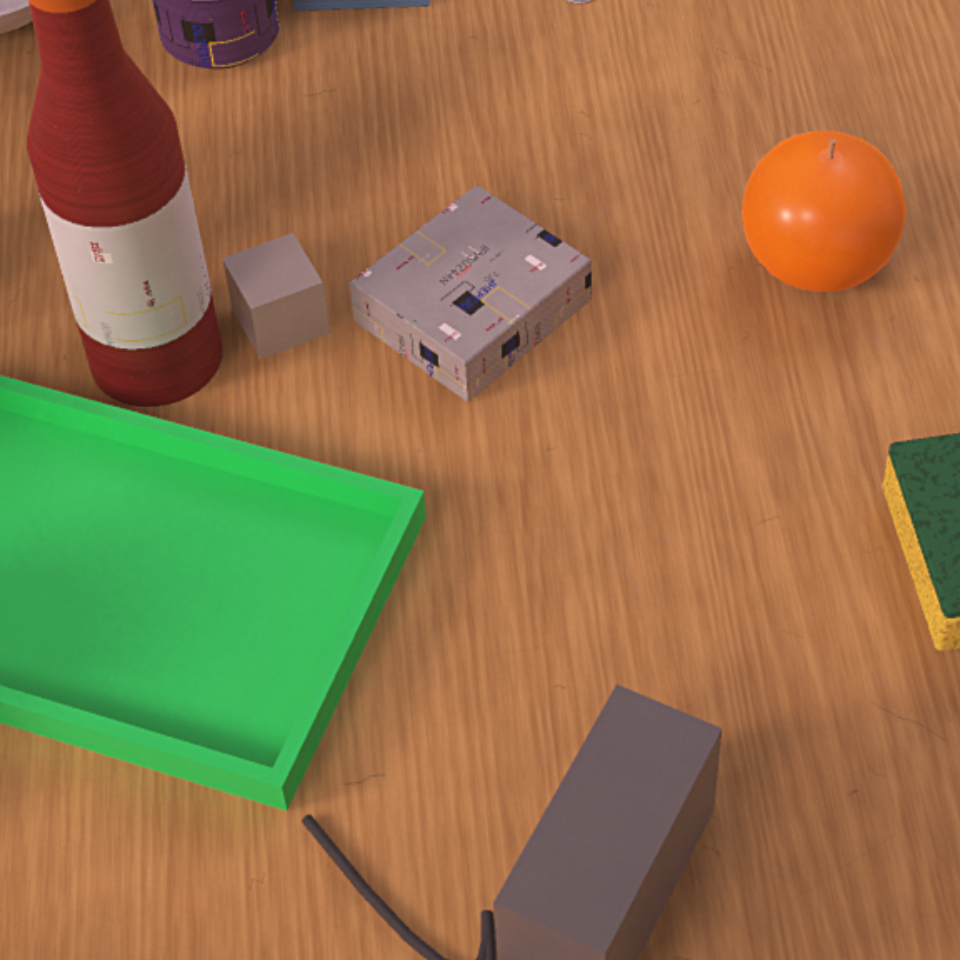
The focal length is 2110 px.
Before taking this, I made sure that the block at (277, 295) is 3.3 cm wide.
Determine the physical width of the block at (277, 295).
3.3 cm
